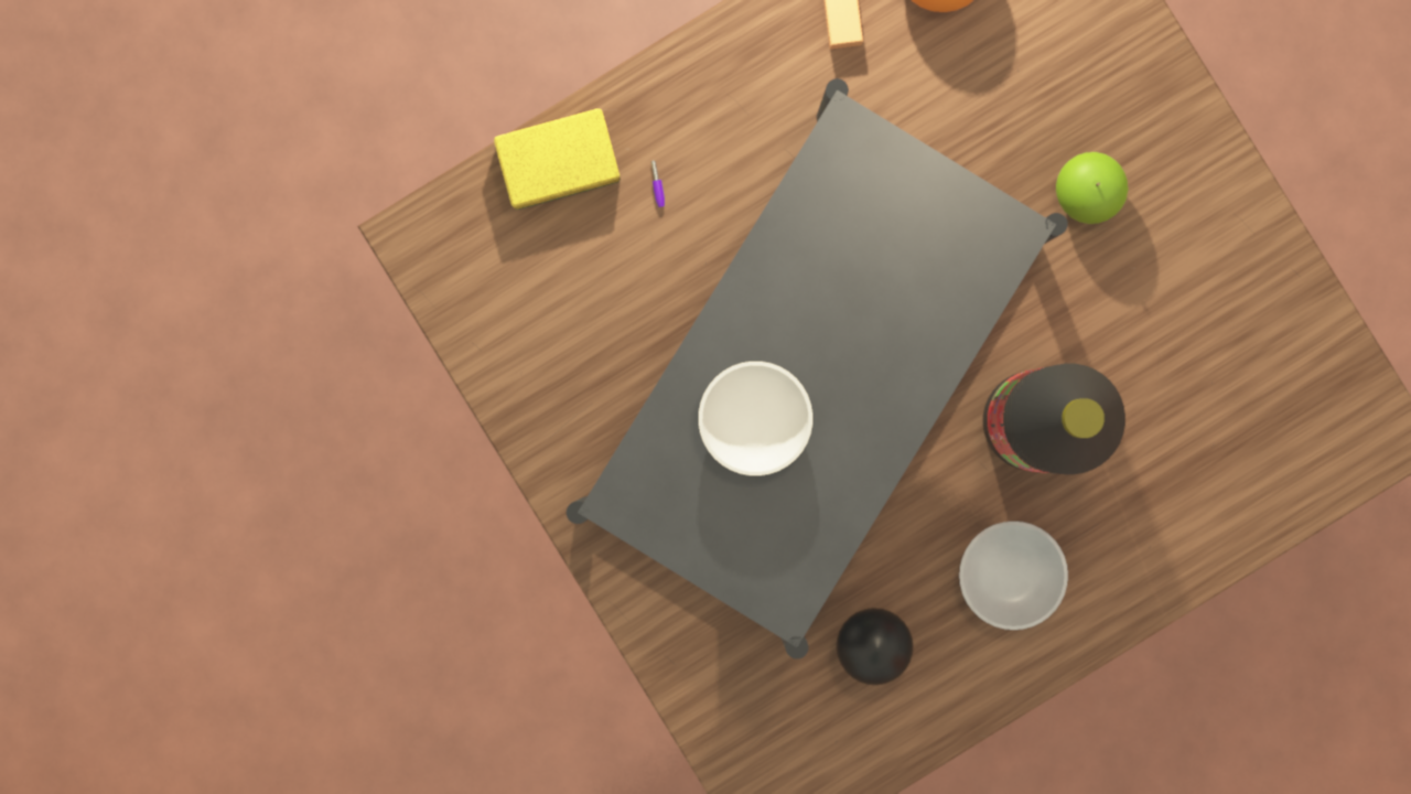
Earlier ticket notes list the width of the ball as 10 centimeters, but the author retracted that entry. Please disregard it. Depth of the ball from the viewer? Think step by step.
Real span ≈ 6.5 cm
Endpoints: (847, 619), (901, 673)
Apparent span = √((901 − 847)² + (673 − 619)²) = 76 px
Focal length ≈ 2590 px
Distance from the camera = focal length × real span / apparent span = 2590 × 6.5 / 76 = 221.5 cm
